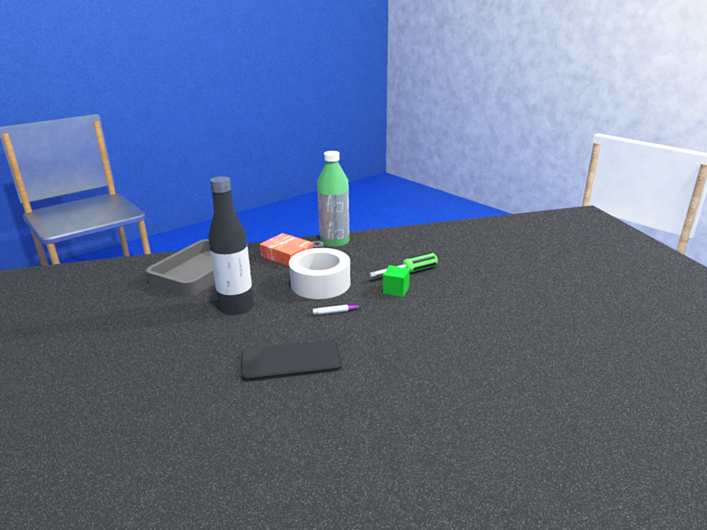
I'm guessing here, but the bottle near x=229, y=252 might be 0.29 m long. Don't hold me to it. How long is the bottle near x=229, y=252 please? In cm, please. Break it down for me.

Distance ≈ 86.9 cm
Endpoints: (220, 177), (236, 314)
Apparent span = √((236 − 220)² + (314 − 177)²) = 138 px
Focal length ≈ 540 px
Physical span = distance × apparent span ÷ focal length = 86.9 × 138 ÷ 540 = 22.2 cm
